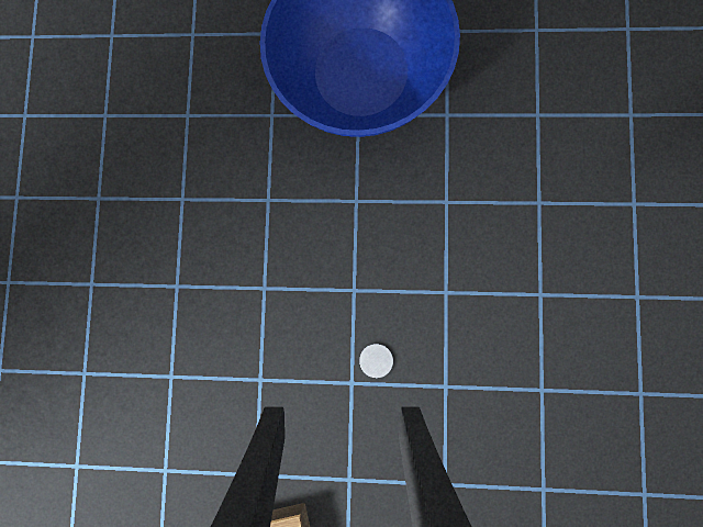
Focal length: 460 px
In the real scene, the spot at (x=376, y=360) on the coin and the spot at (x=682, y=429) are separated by 19 centimeters, point to point.
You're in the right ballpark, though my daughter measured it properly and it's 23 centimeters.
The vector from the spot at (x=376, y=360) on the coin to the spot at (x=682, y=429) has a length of 23 centimeters.
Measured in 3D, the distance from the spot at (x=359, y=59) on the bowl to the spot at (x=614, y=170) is 22 centimeters.
